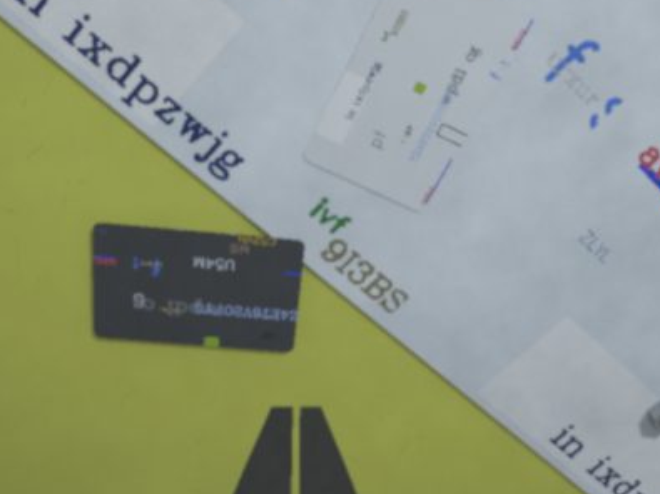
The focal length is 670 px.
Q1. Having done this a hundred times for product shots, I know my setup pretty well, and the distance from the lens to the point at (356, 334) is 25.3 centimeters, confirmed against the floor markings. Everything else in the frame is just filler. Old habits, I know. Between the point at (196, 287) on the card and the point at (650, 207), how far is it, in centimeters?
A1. 16.1

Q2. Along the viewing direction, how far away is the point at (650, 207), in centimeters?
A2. 23.3

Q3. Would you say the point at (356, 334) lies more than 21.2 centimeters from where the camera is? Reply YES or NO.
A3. YES

